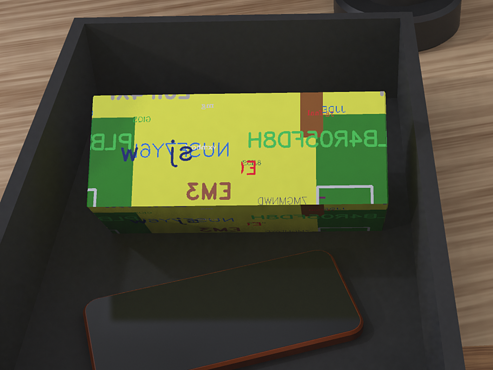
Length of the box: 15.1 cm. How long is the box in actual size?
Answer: From what you told me, 15.1 cm.
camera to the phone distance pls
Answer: Depth: 48.9 cm.
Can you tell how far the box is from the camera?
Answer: The camera is 49.9 cm from the box.
